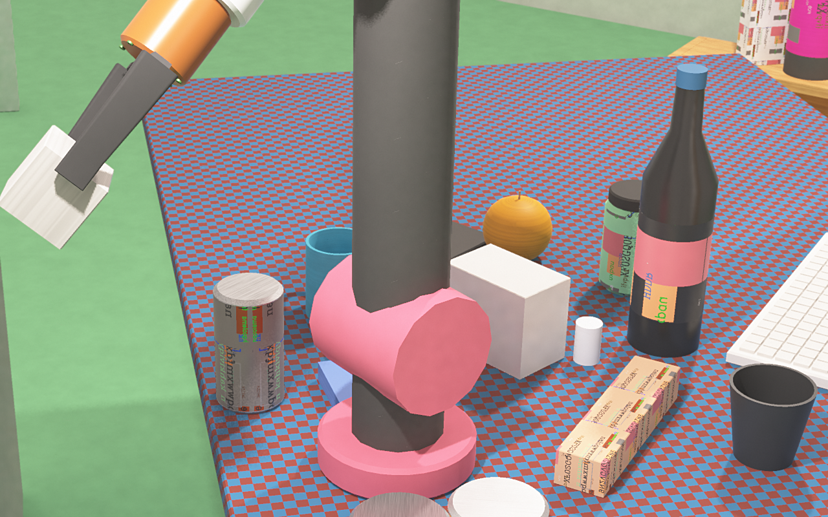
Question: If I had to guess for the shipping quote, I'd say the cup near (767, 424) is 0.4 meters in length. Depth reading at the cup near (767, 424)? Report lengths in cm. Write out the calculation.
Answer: Real size ≈ 10.0 cm
Edge pixels: (773, 364), (773, 470)
Size in the image = 470 - 364 = 106 px
Focal length ≈ 1540 px
Depth = focal length · real size / size in the image = 1540 · 10.0 / 106 = 145.3 cm
